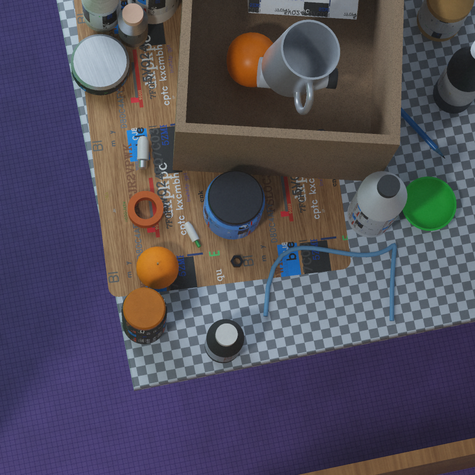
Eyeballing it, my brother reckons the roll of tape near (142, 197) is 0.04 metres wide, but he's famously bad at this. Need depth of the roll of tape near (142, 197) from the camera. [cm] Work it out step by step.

Actual span ≈ 5.0 cm
Endpoints: (128, 209), (163, 209)
Apparent span = 163 − 128 = 35 px
Focal length ≈ 1680 px
Depth = focal length × actual span / apparent span = 1680 × 5.0 / 35 = 240.0 cm
